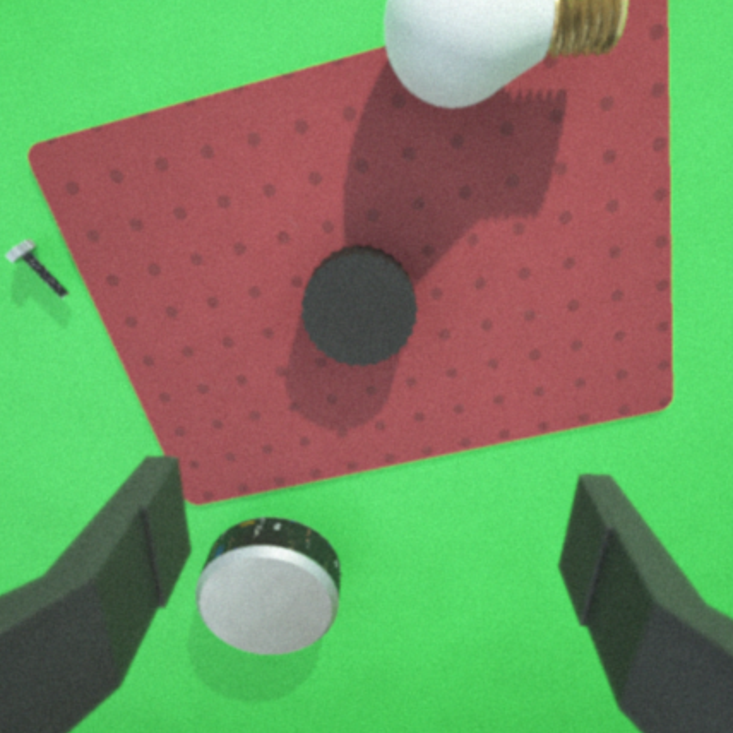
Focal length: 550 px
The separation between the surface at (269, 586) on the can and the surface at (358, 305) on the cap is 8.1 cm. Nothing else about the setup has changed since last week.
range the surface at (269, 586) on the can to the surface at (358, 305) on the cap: 8.1 cm
